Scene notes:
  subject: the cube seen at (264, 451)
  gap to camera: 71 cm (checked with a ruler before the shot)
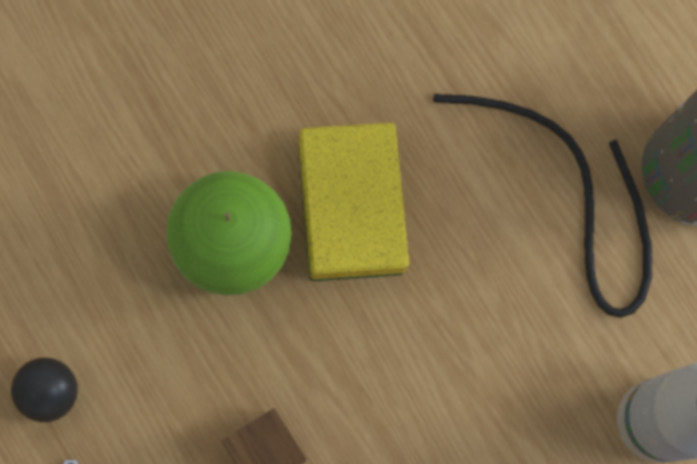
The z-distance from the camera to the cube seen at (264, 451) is 71 cm.
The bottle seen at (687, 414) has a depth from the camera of 66.8 cm.
